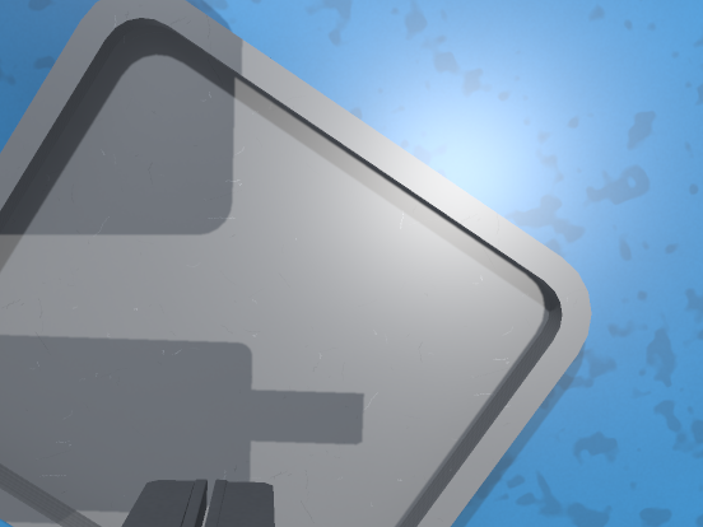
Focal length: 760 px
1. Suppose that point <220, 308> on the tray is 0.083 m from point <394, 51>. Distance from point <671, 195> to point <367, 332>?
About 0.09 m.
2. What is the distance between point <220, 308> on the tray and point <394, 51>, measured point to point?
0.083 m.
